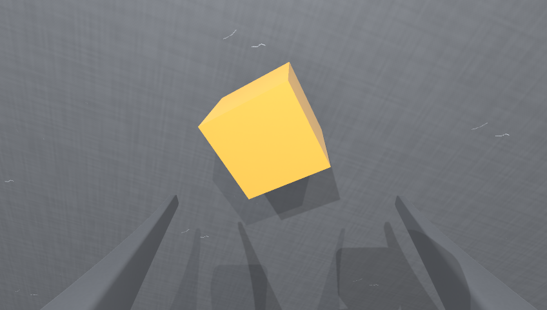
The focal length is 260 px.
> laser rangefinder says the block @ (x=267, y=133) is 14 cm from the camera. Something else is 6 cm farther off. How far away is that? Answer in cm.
20 cm.
